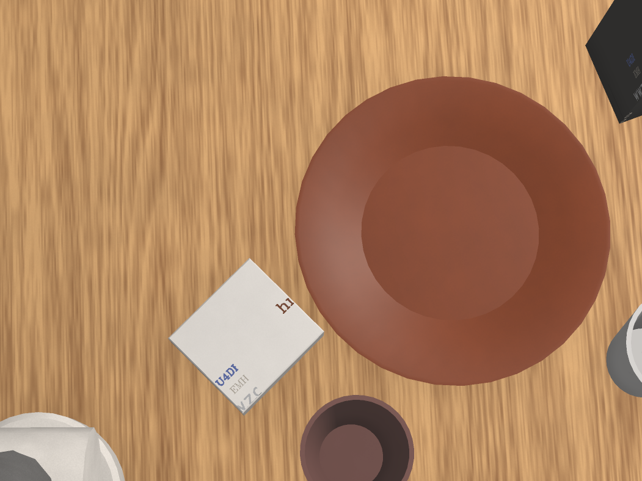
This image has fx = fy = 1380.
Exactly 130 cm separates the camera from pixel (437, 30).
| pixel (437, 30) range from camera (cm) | 130 |
